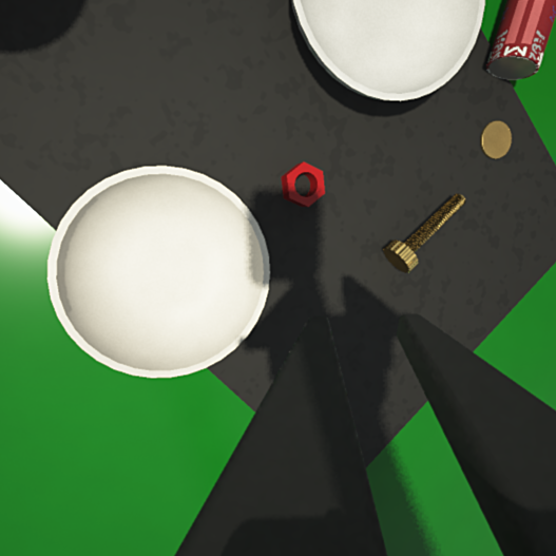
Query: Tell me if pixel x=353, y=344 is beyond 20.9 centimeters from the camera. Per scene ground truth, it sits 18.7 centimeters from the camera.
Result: nope
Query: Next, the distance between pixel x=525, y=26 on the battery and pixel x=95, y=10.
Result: about 17 centimeters
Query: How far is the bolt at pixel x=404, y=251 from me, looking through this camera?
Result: about 17 centimeters
